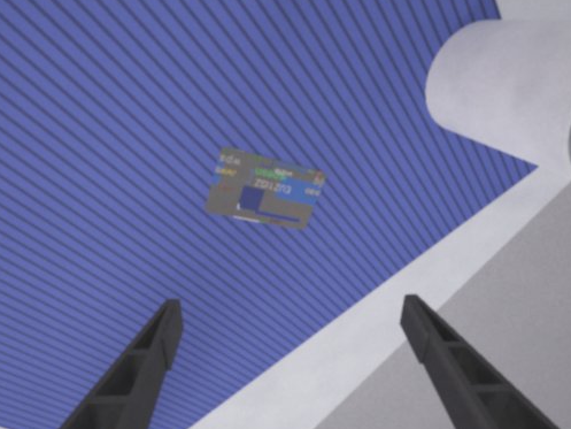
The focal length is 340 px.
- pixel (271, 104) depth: 234 millimeters
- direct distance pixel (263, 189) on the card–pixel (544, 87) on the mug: 179 millimeters
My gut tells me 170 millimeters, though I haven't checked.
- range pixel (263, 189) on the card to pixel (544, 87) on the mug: 179 millimeters
